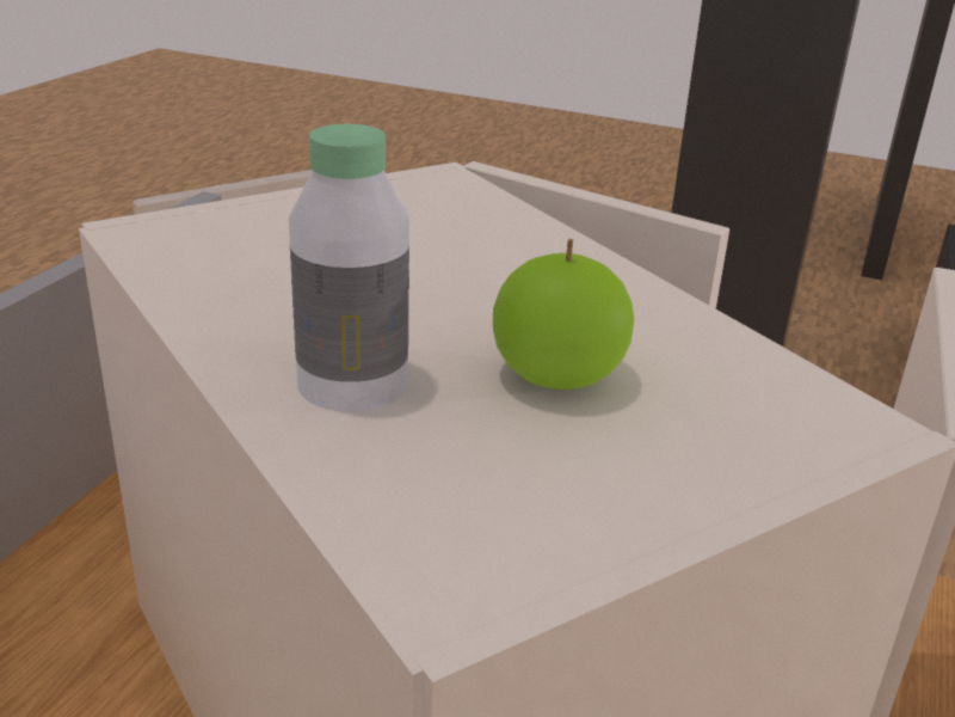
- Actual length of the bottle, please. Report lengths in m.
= 0.12
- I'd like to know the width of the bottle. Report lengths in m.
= 0.048
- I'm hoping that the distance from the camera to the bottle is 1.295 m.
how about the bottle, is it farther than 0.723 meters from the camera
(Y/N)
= N
